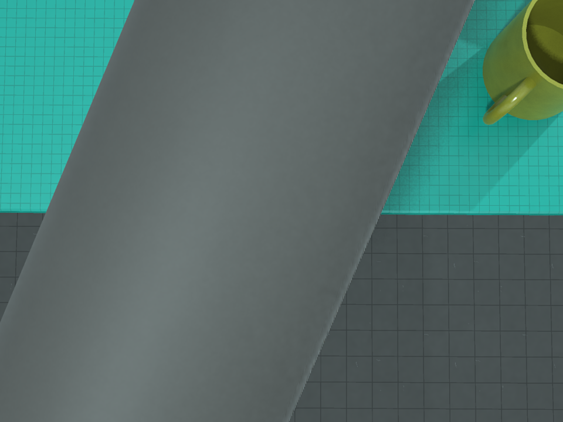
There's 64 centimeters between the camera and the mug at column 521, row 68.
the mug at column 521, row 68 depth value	64 centimeters.
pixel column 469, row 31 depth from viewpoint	74.4 centimeters.
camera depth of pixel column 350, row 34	17.8 centimeters.
